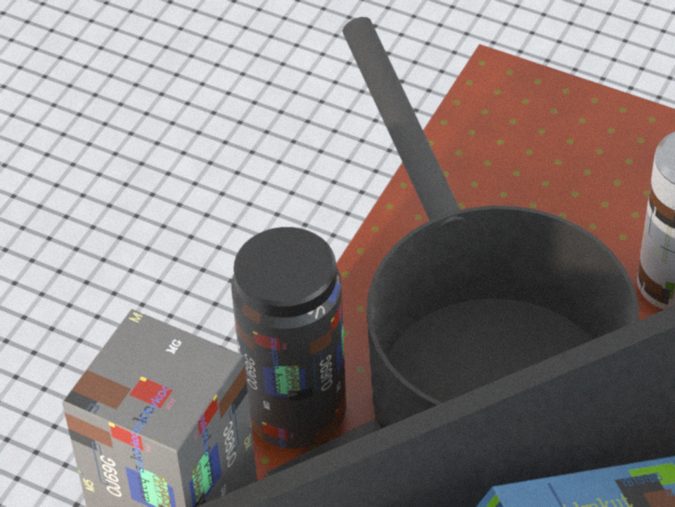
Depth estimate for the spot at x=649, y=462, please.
Looks like 113 centimetres.
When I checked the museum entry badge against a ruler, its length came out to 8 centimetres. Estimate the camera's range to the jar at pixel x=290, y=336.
It's 117 centimetres away.
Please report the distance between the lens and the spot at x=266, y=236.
Somewhere near 119 centimetres.
